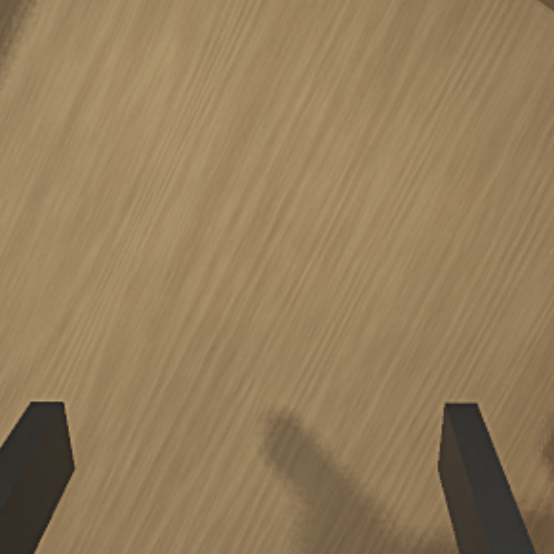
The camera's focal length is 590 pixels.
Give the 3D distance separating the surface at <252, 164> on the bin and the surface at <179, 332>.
About 6 cm
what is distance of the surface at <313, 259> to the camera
About 19 cm
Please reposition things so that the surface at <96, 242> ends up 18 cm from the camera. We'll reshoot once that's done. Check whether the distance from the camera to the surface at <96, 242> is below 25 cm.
Yes
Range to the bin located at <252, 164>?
About 17 cm
